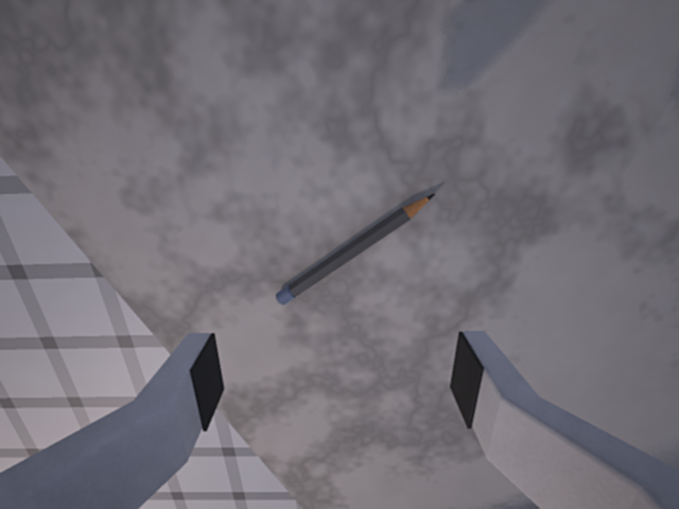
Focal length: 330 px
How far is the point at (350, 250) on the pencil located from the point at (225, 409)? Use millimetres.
About 136 mm.
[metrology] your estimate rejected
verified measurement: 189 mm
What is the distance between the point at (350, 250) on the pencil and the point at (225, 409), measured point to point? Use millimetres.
189 mm, as you mentioned.
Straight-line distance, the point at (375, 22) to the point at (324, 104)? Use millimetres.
50 mm
